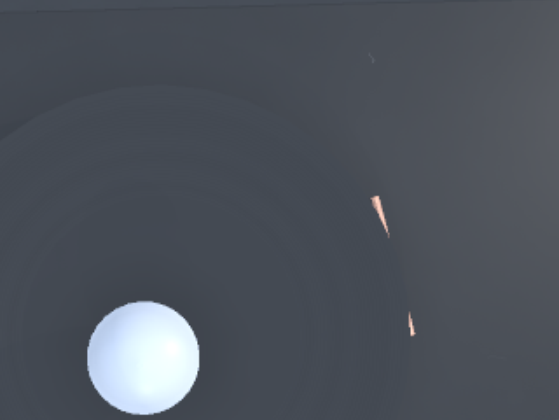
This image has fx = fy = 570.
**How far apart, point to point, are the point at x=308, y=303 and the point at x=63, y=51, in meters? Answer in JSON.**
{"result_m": 0.2}

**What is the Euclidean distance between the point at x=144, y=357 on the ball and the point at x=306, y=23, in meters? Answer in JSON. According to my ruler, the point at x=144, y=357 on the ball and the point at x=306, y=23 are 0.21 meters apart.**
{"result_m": 0.21}

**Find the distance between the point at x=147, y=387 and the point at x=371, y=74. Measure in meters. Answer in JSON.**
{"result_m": 0.22}

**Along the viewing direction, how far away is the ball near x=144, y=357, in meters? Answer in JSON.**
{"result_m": 0.24}

